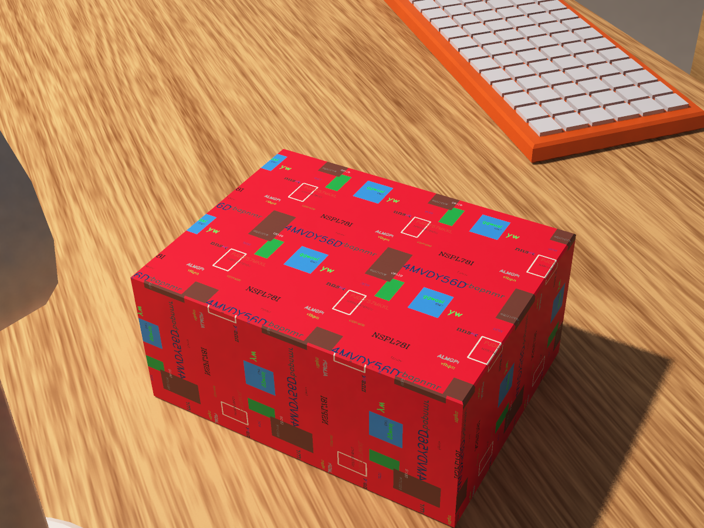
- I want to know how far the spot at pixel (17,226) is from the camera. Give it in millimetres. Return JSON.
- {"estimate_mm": 243}
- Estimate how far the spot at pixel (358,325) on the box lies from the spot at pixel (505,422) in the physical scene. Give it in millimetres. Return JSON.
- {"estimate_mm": 87}
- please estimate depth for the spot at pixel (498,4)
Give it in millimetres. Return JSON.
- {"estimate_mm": 801}
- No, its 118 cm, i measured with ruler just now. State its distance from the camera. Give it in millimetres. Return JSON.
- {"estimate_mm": 1180}
